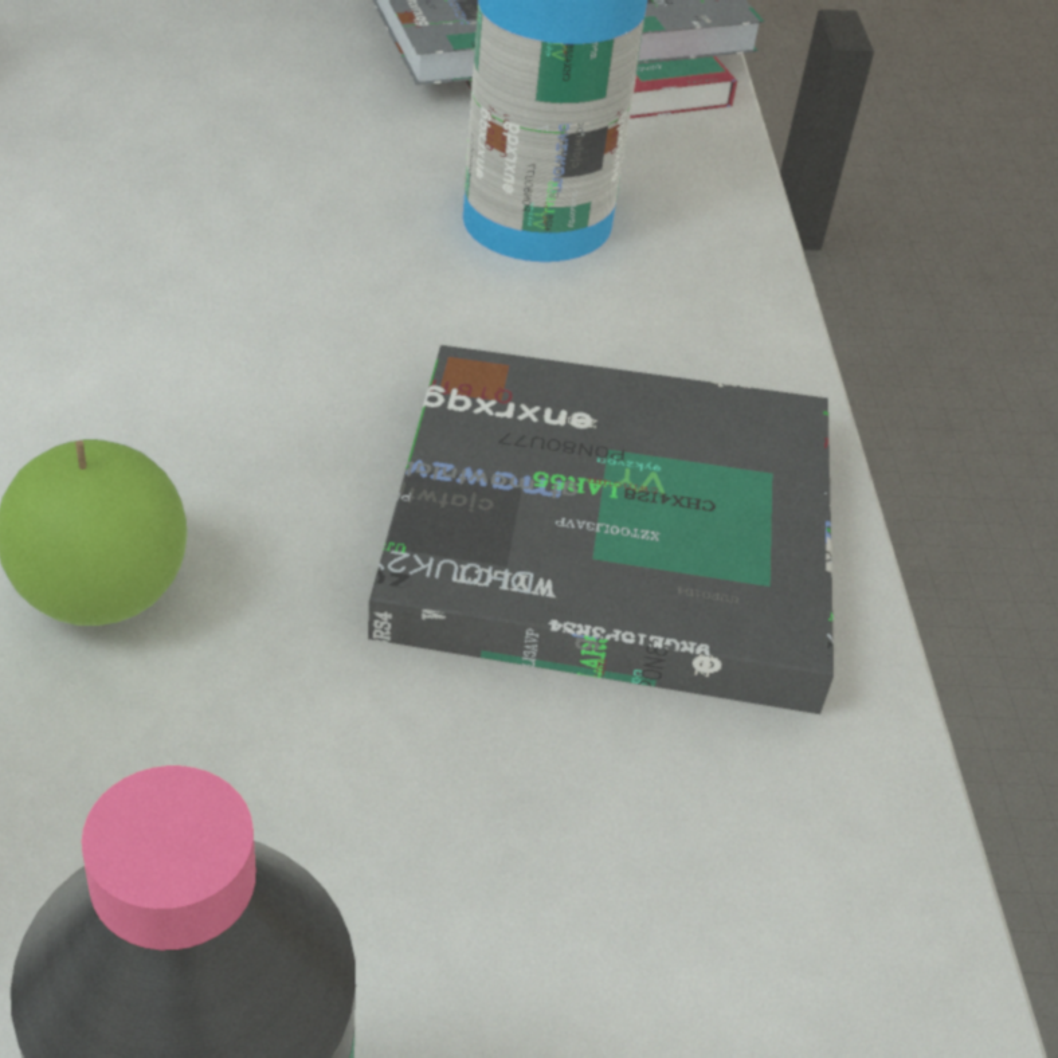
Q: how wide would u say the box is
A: 5.7 inches
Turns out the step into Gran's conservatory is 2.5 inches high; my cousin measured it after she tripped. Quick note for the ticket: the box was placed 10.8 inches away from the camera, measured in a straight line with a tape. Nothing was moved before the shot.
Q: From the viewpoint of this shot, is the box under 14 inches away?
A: yep
